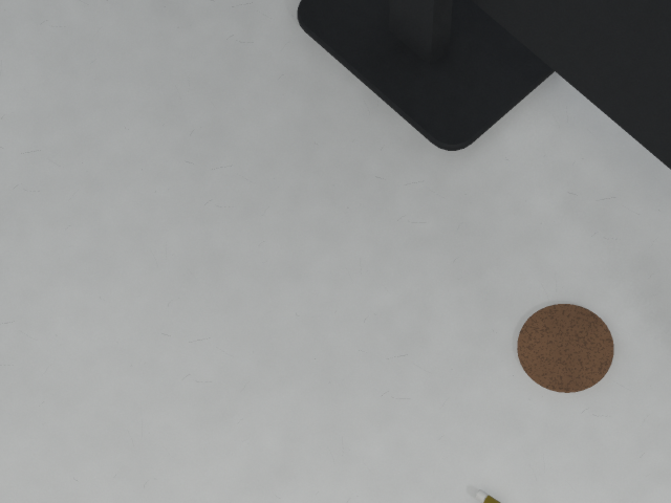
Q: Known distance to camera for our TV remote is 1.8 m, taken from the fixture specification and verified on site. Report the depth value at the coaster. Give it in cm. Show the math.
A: True size ≈ 8.6 cm
Endpoints: (517, 348), (613, 348)
Size in pixels = 613 - 517 = 96 px
Focal length ≈ 2940 px
Distance from the camera = focal length · true size / size in pixels = 2940 · 8.6 / 96 = 263.4 cm
